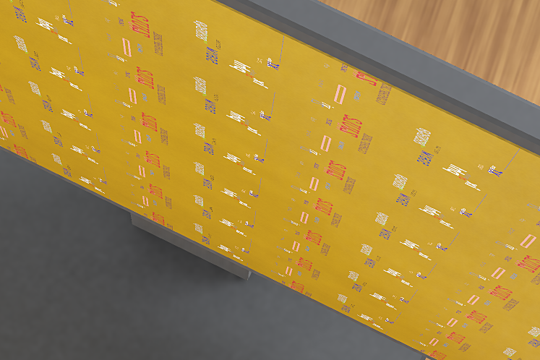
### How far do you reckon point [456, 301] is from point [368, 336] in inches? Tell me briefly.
Around 9.7 in, point to point.

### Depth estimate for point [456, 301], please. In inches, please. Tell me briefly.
The depth is 28 in.

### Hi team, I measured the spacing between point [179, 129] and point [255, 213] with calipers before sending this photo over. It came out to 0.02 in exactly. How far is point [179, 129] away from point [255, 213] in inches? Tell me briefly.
Roughly 3.2 in. The 0.02 in figure must have the wrong number or unit.

